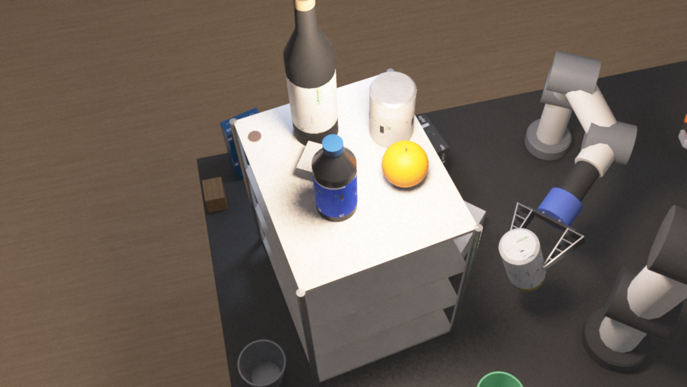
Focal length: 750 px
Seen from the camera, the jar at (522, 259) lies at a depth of 51.1 inches.
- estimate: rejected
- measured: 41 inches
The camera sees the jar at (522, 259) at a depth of 41 inches.
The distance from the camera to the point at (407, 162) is 36 inches.
